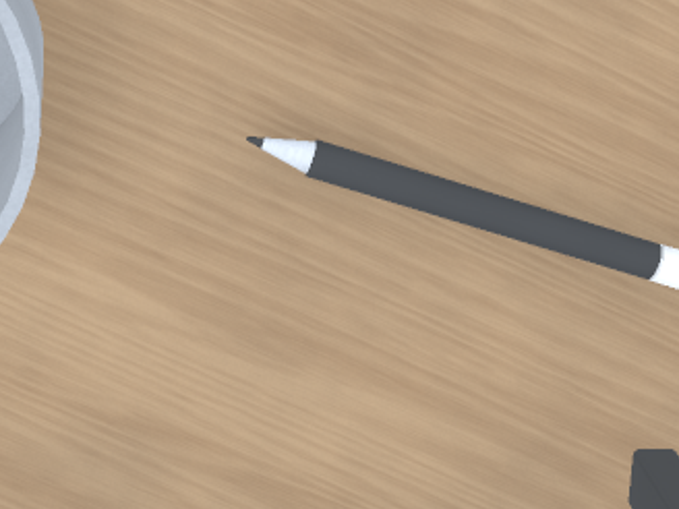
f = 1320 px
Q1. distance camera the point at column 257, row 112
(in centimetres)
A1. The camera is 35.5cm from the point at column 257, row 112.

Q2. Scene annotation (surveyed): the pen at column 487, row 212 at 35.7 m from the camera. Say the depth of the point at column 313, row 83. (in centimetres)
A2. 35.4cm or so.

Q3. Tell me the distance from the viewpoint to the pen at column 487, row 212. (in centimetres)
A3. About 35.7cm, going by the photo. Is 35.7 m a typo?

